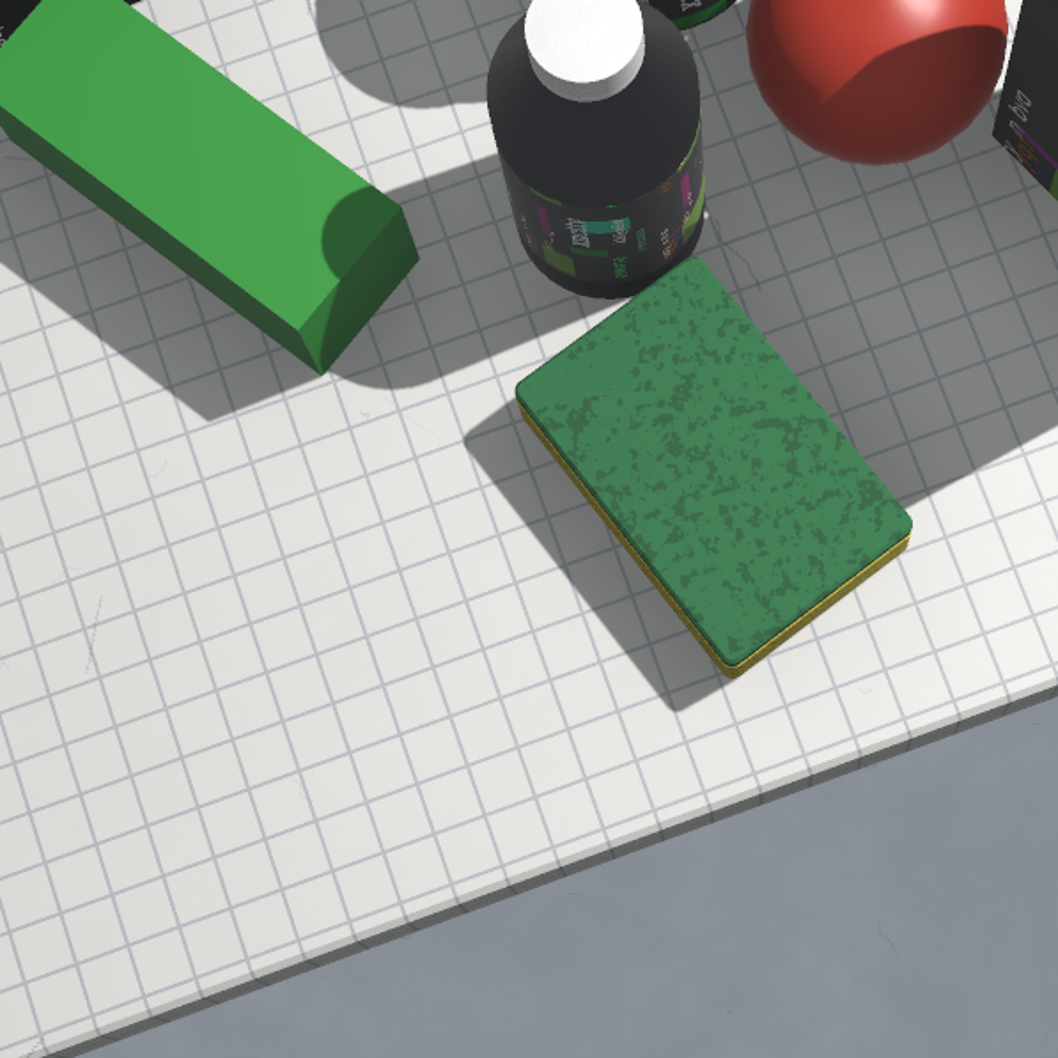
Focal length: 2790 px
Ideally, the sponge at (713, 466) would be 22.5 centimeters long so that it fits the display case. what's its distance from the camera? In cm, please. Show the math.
Physical span ~ 10.5 cm
Edges: (602, 321), (827, 609)
Span in pixels = sqrt((827 - 602)**2 + (609 - 321)**2) = 365 px
Depth = focal length * physical span / span in pixels = 2790 * 10.5 / 365 = 80.3 cm
